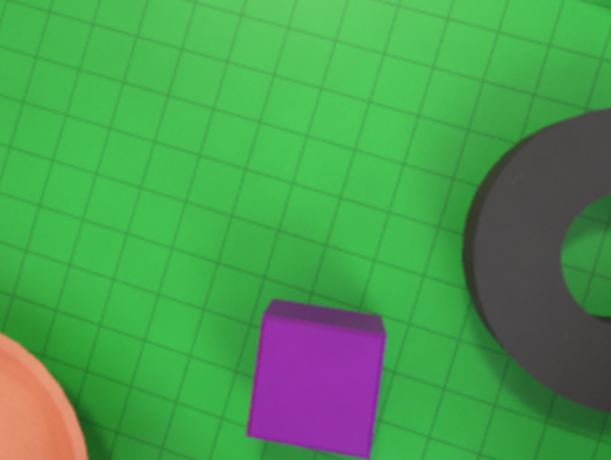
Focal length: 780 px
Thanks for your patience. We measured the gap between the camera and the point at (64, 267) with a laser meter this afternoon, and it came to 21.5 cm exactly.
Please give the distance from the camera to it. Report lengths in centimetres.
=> 21.5 cm.
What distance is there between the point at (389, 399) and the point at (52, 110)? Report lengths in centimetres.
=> Around 12.2 cm.
